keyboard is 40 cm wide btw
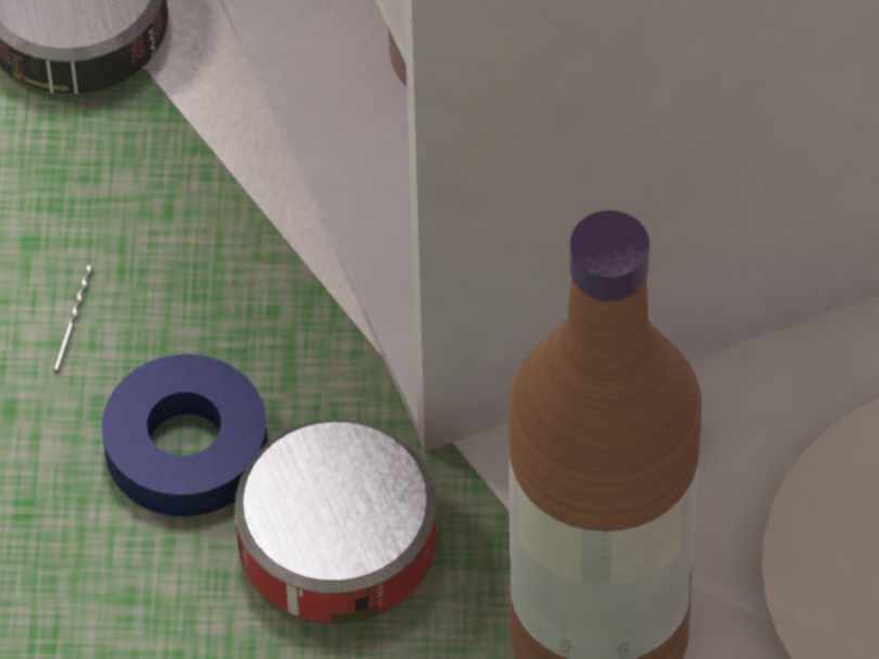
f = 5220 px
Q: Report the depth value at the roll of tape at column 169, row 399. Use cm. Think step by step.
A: Physical span ≈ 7.0 cm
Endpoints: (102, 441), (265, 429)
Span in pixels = sqrt((265 - 102)^2 + (441 - 429)^2) = 163 px
Distance = focal length * physical span / span in pixels = 5220 * 7.0 / 163 = 224.2 cm
